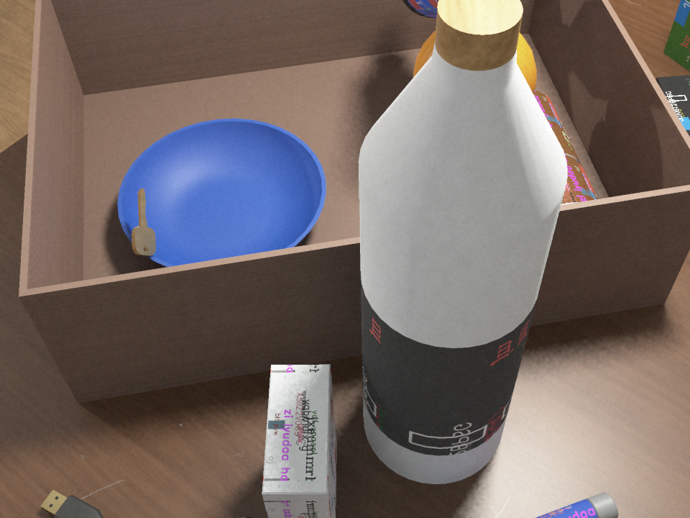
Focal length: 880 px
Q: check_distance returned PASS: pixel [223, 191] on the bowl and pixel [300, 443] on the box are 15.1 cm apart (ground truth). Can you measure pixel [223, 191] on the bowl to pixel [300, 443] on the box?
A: 15.1 cm.
